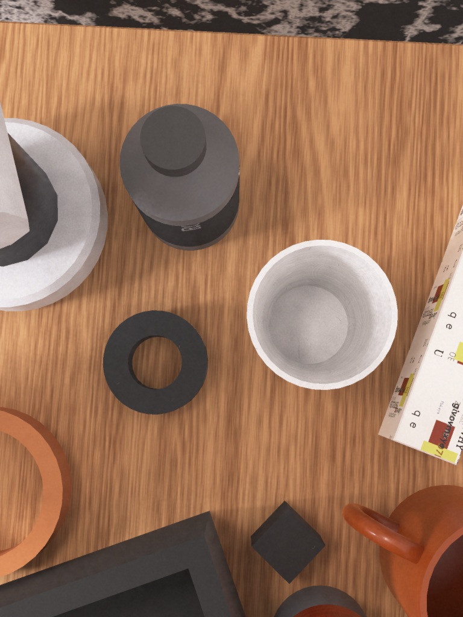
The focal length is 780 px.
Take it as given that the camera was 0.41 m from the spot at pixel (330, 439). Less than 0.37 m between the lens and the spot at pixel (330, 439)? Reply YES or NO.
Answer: NO.
